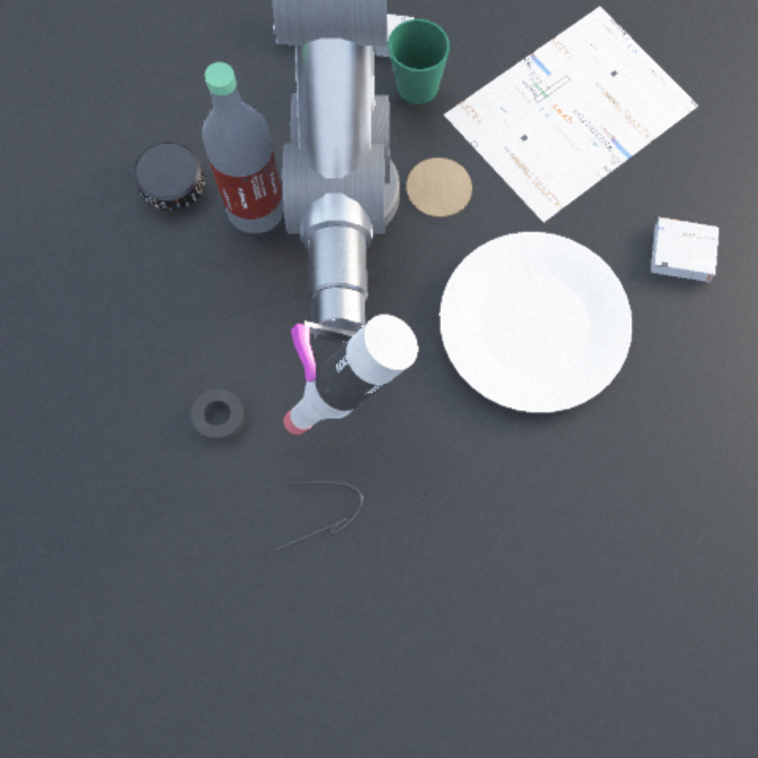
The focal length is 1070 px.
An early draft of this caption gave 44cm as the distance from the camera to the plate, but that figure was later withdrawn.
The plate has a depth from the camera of 140cm.
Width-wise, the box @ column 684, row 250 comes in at 8cm.
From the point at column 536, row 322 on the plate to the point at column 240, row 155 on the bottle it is 42cm.
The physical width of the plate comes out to 25cm.
